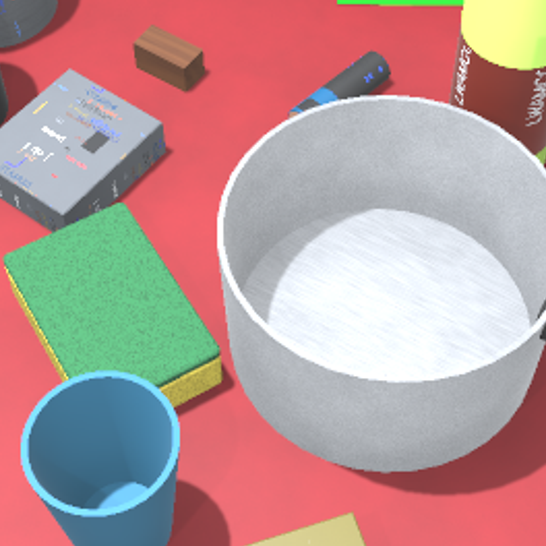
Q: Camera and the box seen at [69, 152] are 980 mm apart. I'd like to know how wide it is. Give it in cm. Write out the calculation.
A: Depth = 98.0 cm (from the question)
Endpoints: (10, 204), (128, 103)
Apparent size = sqrt((128 - 10)**2 + (204 - 103)**2) = 155 px
Focal length ~ 1240 px
True size = depth * apparent size / focal length = 98.0 * 155 / 1240 = 12.2 cm
